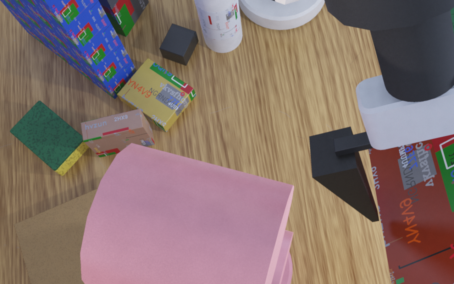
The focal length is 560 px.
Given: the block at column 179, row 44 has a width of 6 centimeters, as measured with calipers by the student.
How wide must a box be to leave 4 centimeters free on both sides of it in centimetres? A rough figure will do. 14 centimeters
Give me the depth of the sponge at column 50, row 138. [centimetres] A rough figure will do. around 101 centimeters
